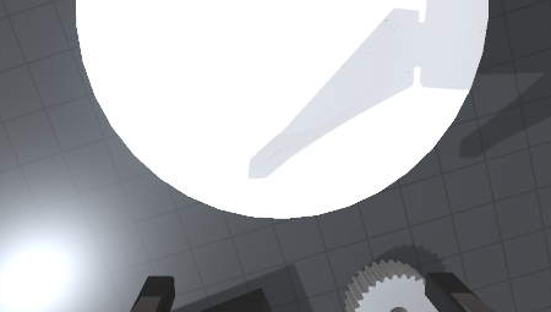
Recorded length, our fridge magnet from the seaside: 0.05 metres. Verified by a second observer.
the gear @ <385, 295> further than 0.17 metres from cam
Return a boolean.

True

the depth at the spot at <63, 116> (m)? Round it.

0.2 metres.

